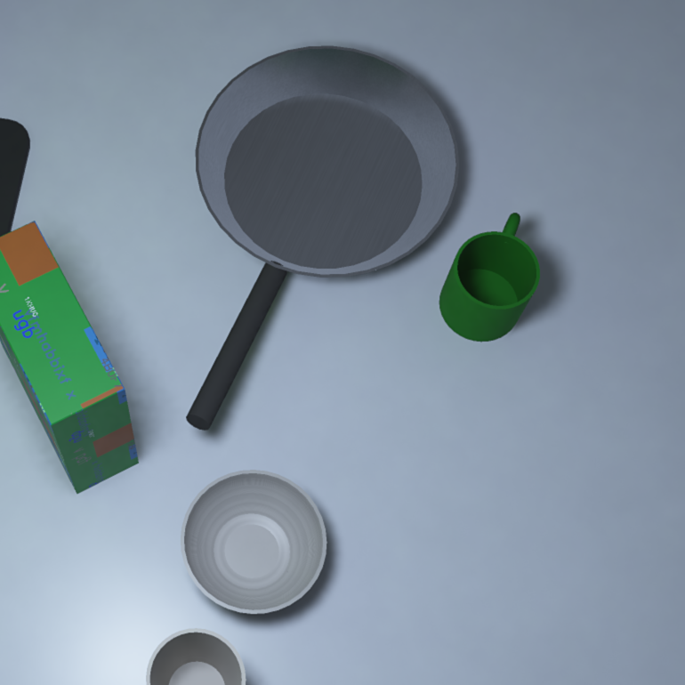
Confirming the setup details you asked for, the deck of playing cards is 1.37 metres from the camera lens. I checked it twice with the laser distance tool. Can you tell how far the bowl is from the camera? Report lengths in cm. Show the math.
Actual size ~ 12.0 cm
Edges: (181, 541), (326, 541)
Size in the image = 326 - 181 = 145 px
Focal length ~ 1300 px
Depth = focal length * actual size / size in the image = 1300 * 12.0 / 145 = 107.6 cm
